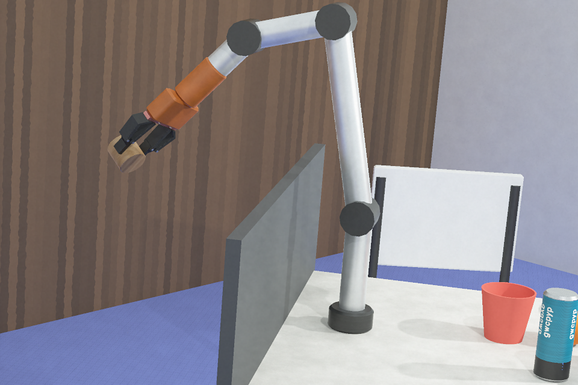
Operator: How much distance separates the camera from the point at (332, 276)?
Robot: 7.4 feet.
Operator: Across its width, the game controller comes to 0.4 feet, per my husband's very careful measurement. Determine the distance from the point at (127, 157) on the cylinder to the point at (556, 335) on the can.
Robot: 2.4 feet.
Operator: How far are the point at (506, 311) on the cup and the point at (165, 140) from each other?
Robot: 2.1 feet.
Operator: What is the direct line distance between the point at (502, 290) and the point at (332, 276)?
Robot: 1.2 feet.
